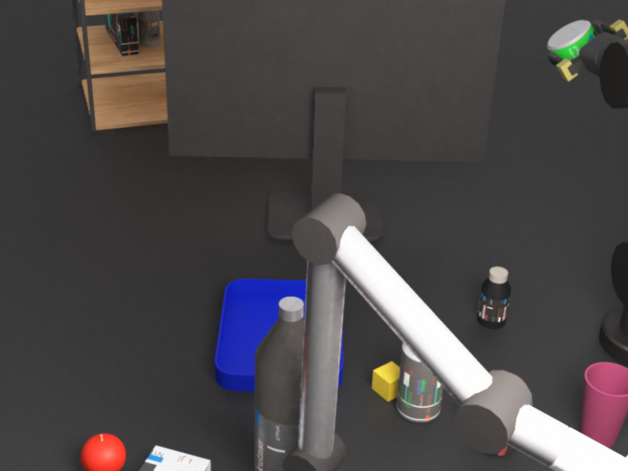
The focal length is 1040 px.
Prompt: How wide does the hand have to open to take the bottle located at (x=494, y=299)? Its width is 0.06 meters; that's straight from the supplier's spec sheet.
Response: 0.06 meters

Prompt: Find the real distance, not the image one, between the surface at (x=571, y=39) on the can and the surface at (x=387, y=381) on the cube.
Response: 0.91 meters

